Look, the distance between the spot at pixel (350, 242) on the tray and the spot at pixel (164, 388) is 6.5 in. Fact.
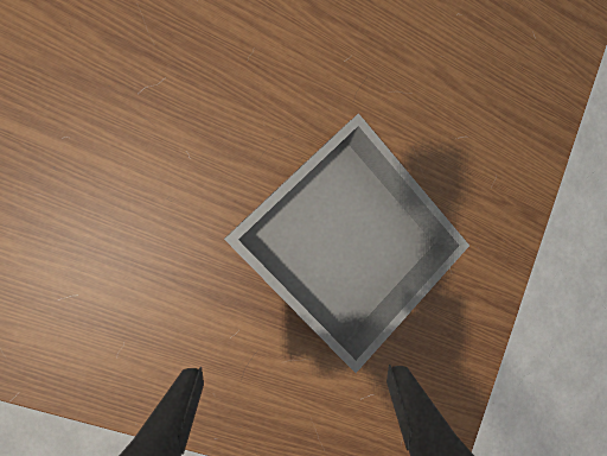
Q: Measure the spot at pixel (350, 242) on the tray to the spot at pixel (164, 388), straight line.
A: 6.5 in
